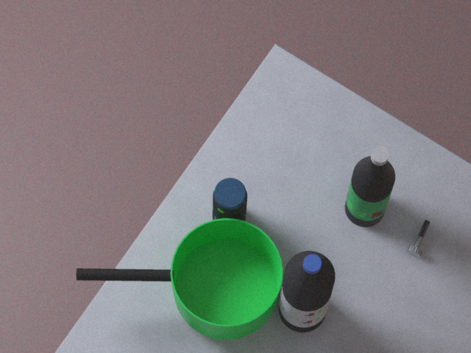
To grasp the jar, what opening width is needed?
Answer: 6 cm
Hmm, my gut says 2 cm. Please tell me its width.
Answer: 6 cm
